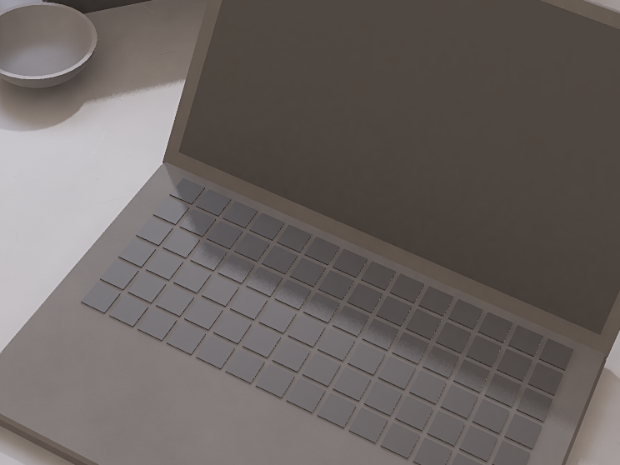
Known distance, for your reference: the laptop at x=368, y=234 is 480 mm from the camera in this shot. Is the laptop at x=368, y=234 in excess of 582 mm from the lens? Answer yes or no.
no
